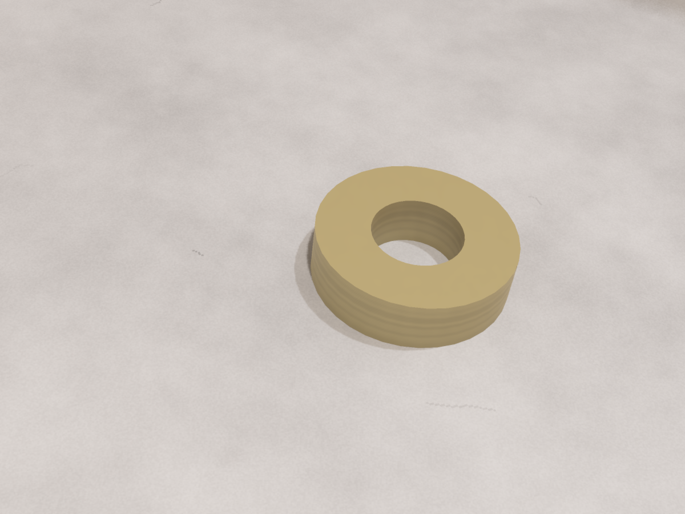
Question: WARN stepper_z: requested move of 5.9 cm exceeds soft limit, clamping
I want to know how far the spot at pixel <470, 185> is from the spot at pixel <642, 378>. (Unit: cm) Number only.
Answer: 8.9

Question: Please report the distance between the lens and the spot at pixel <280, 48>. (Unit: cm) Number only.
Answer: 43.9

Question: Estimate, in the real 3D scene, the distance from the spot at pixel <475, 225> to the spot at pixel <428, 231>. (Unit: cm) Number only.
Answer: 2.1

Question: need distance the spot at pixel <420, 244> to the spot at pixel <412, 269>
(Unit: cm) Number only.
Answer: 3.8

